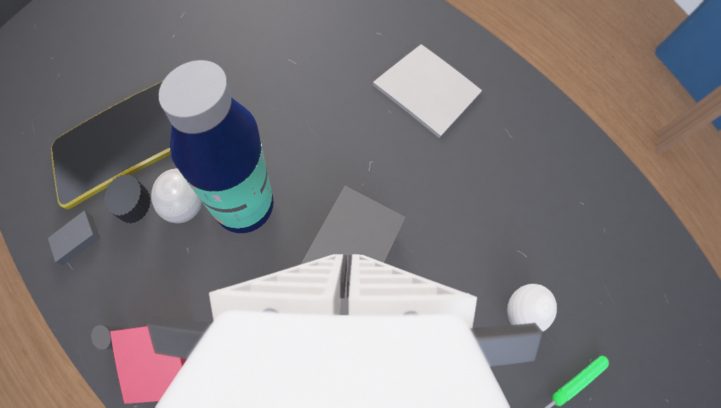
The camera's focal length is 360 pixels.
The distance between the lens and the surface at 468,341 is 7 centimeters.
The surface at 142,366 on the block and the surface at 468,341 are 20 centimeters apart.
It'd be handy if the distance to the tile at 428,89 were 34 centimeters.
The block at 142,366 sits 17 centimeters from the camera.
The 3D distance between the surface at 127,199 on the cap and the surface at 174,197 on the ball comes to 5 centimeters.
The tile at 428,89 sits 32 centimeters from the camera.
